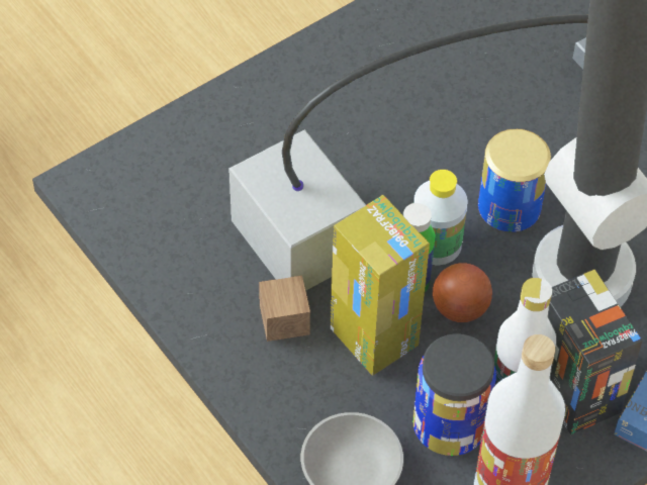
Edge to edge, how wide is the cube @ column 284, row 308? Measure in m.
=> 0.05
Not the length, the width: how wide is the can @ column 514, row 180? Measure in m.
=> 0.07
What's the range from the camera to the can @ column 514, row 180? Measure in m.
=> 2.12
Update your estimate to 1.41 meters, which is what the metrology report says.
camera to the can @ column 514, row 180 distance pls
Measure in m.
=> 1.41
